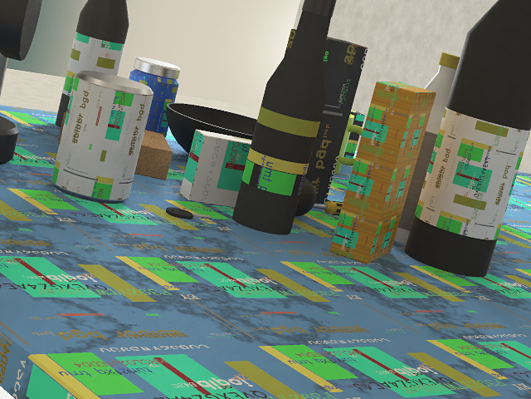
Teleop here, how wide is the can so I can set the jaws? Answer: About 0.07 m.
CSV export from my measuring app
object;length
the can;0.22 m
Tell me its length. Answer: Based on your figure, 0.22 m.
